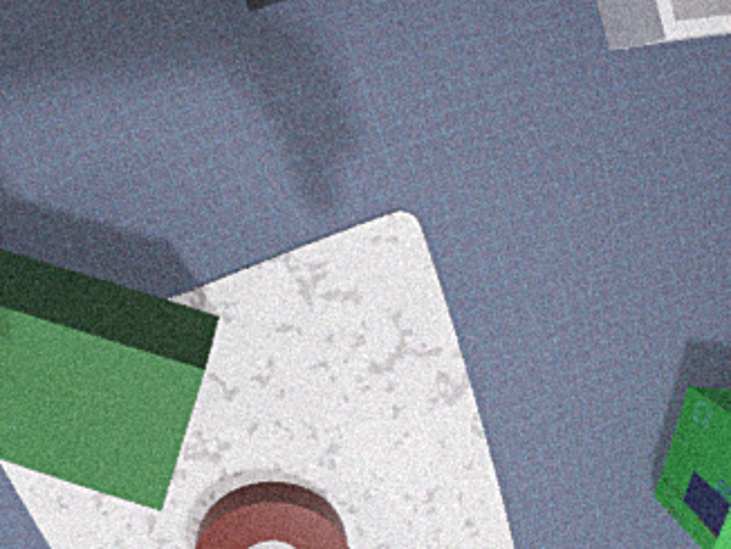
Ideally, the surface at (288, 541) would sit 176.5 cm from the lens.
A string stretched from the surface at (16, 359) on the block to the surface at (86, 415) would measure 2.9 cm.
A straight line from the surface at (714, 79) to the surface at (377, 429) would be 22.6 cm long.
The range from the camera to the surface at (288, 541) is 27.1 cm.
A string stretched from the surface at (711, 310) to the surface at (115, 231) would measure 27.6 cm.
